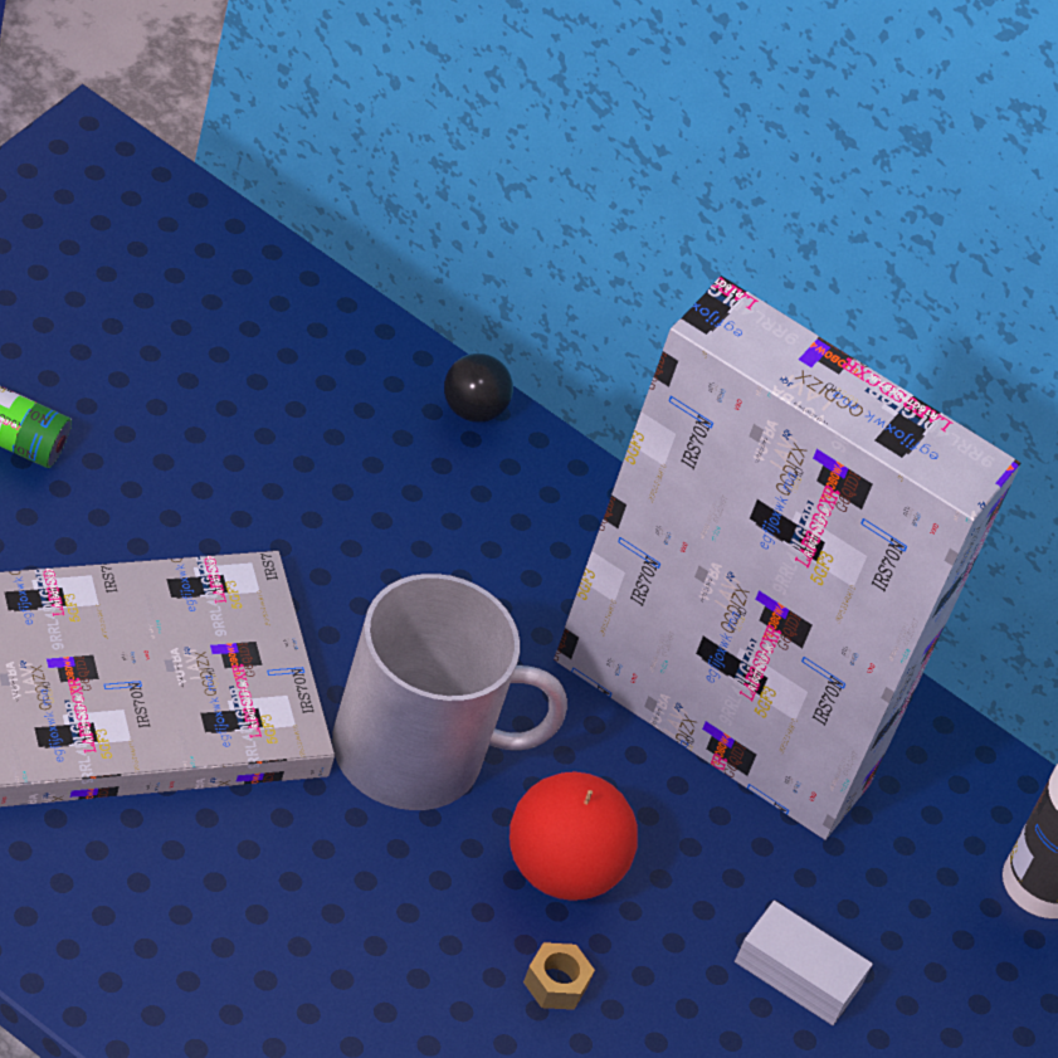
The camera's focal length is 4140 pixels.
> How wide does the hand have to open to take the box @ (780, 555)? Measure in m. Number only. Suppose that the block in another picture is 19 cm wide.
0.2
